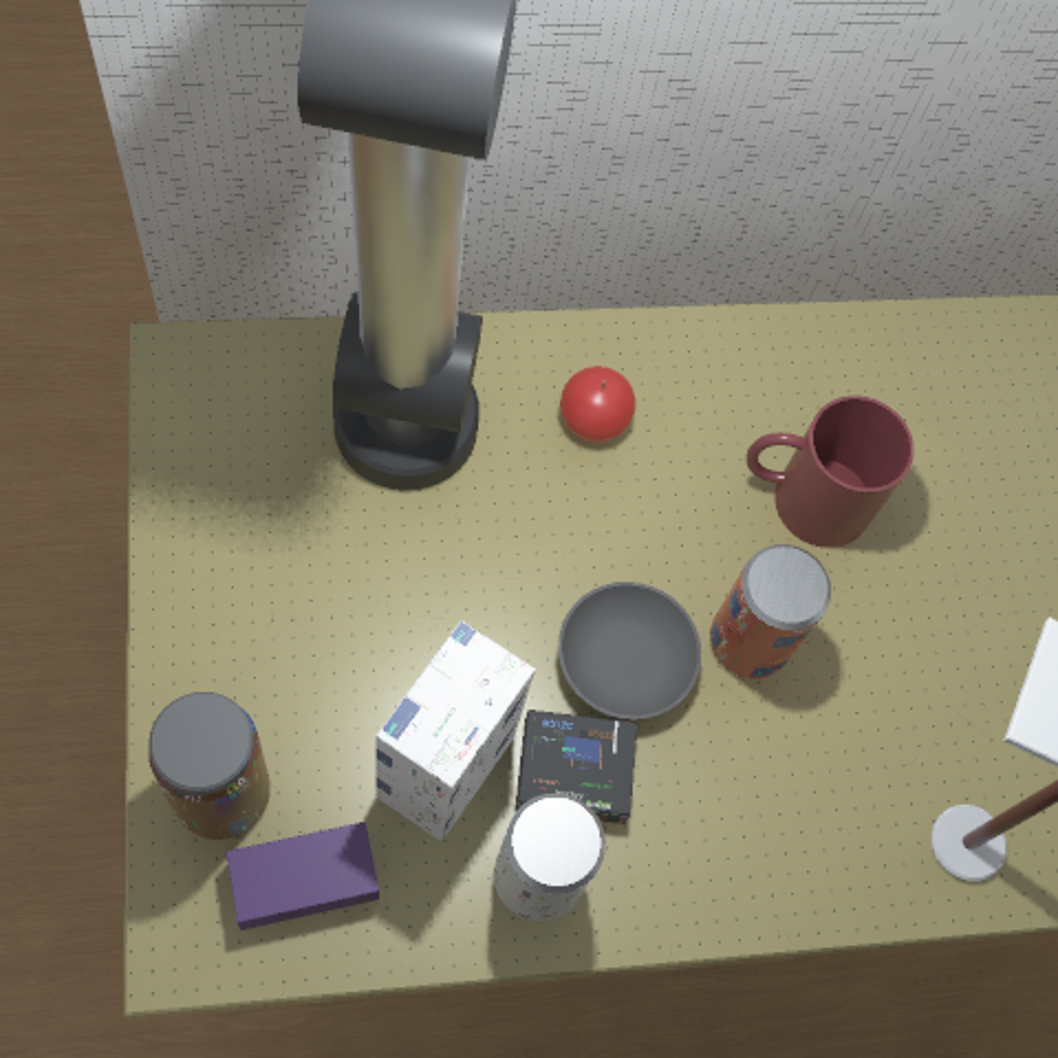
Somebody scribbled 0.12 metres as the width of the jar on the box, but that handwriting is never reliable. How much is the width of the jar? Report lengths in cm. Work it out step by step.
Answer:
Depth ~ 97.3 cm
Opposite edges: (161, 789), (258, 741)
Size in the image = sqrt((258 - 161)**2 + (789 - 741)**2) = 108 px
Focal length ~ 1520 px
Real size = depth * size in the image / focal length = 97.3 * 108 / 1520 = 6.9 cm
